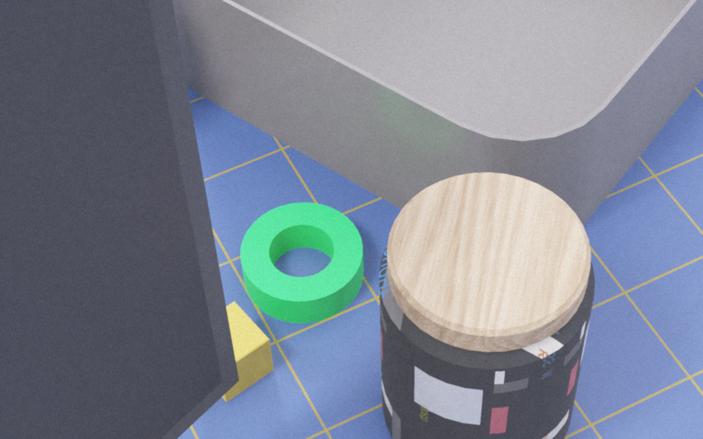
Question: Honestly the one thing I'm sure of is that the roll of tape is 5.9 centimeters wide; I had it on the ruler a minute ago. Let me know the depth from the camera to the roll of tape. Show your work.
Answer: True span ~ 5.9 cm (from the question)
Edges: (242, 270), (362, 255)
Apparent span = sqrt((362 - 242)**2 + (270 - 255)**2) = 121 px
Focal length ~ 1430 px
Depth = focal length * true span / apparent span = 1430 * 5.9 / 121 = 69.7 cm
